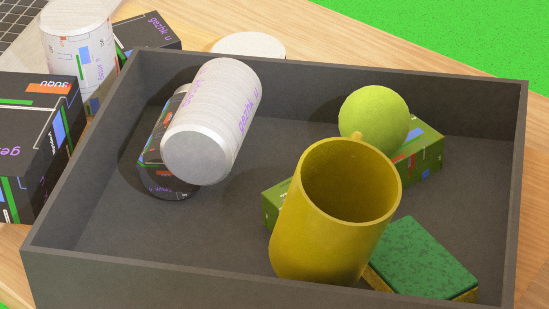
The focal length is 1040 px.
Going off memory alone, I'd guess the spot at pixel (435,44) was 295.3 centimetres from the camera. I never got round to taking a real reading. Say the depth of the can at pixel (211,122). 89.6 centimetres.
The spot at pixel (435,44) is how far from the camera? 254.3 centimetres.
